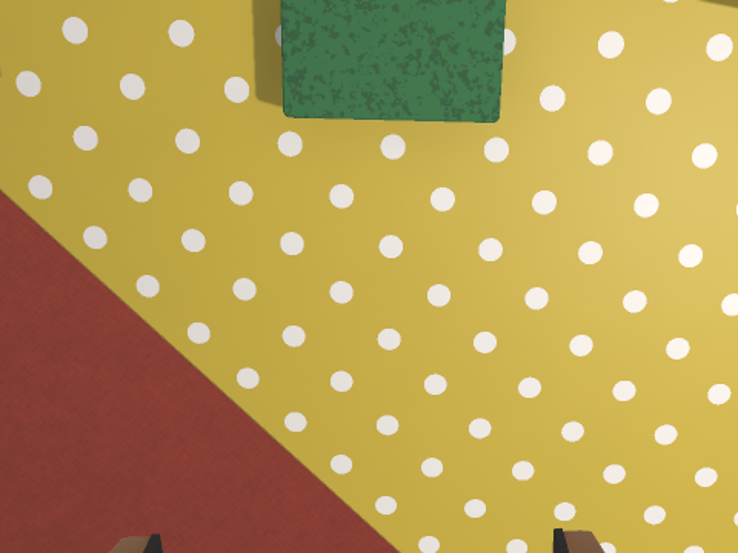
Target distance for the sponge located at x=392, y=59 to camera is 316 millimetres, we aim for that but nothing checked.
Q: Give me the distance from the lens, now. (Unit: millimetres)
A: 388 millimetres
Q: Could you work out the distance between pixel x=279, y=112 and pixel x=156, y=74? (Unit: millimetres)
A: 71 millimetres
